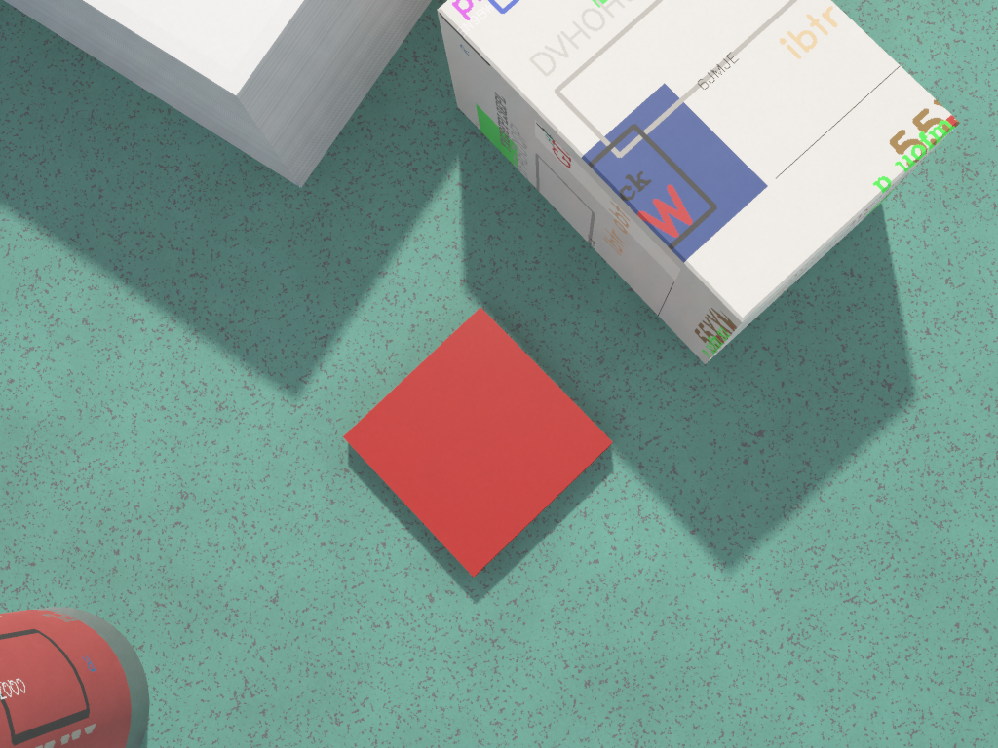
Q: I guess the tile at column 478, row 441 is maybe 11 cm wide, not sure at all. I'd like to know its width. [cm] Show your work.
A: Distance ≈ 33.3 cm
Endpoints: (408, 506), (546, 374)
Span in pixels = √((546 - 408)² + (506 - 374)²) = 191 px
Focal length ≈ 1080 px
Real span = distance · span in pixels / focal length = 33.3 · 191 / 1080 = 5.9 cm
